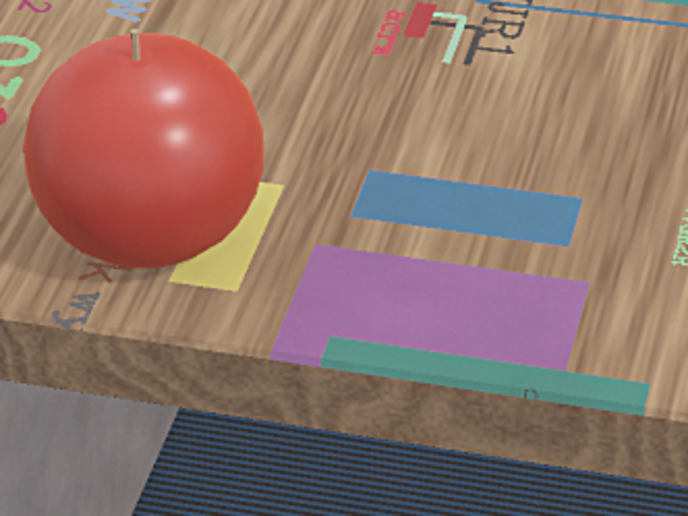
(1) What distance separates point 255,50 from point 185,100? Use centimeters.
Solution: About 14.2 cm apart.
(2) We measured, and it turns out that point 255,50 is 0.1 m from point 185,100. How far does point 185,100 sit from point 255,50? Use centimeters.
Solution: From what you told me, 10 cm.
